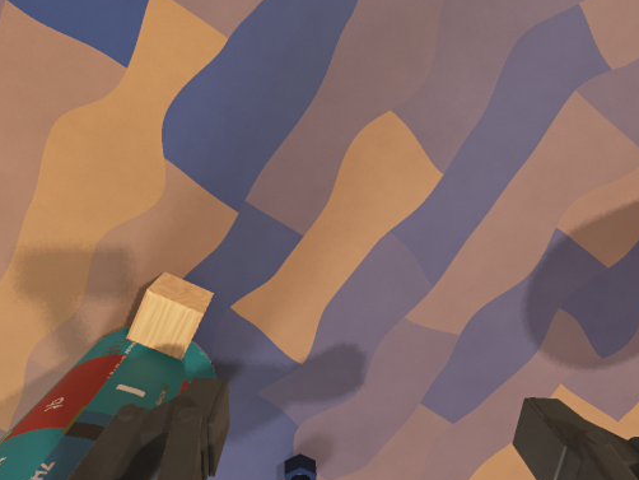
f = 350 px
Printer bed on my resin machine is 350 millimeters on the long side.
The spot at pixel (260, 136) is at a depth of 167 millimeters.
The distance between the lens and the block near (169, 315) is 157 millimeters.
